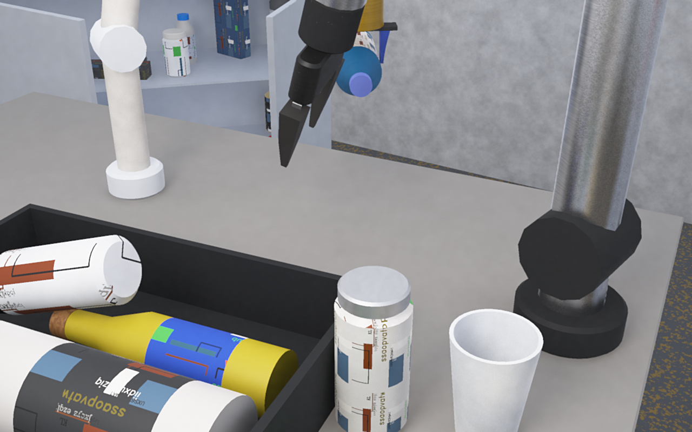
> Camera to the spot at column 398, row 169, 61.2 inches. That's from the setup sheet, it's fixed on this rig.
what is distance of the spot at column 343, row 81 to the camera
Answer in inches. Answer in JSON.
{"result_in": 59}
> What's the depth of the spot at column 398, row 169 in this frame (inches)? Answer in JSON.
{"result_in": 61.2}
